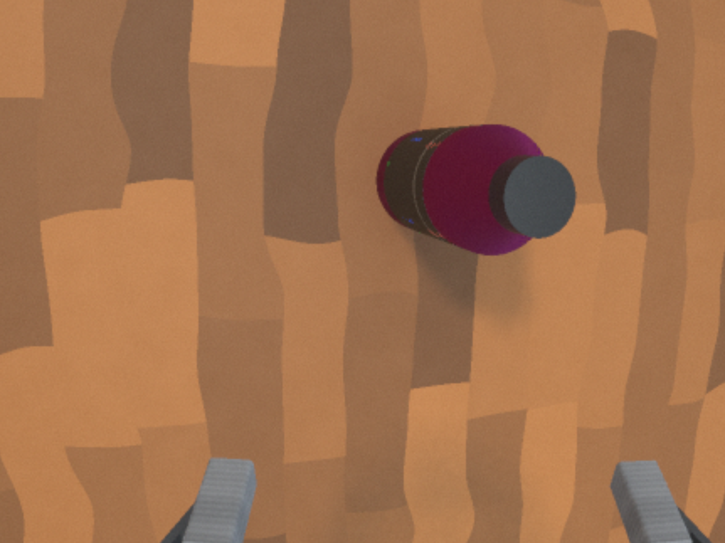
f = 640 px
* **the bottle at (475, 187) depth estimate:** 24 centimeters
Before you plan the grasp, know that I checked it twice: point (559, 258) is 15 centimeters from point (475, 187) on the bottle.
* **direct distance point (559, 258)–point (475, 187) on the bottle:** 15 centimeters
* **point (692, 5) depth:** 35 centimeters
